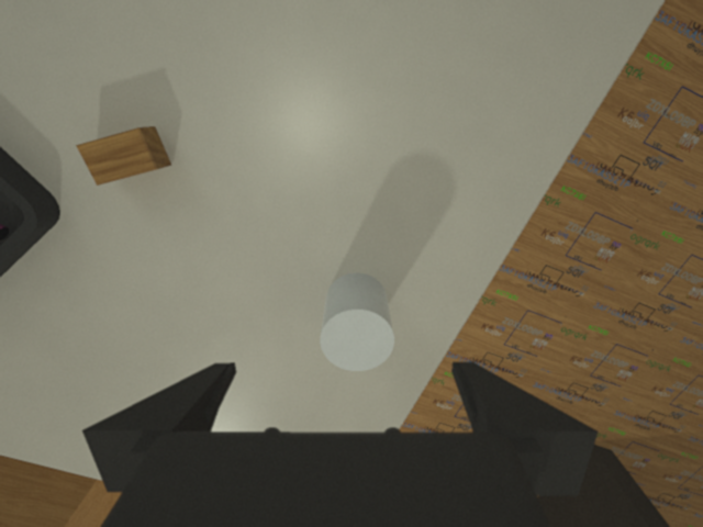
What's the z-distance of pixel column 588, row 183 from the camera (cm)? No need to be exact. It's 107 centimeters away.
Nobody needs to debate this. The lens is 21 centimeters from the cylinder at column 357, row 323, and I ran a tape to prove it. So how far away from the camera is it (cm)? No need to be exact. The stated value is 21 centimeters.
